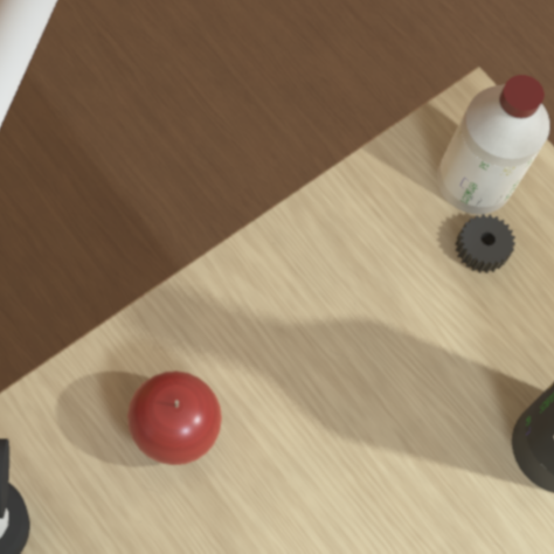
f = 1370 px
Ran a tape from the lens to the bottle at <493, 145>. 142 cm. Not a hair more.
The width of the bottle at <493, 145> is 8.4 cm.
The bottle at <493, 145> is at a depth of 142 cm.
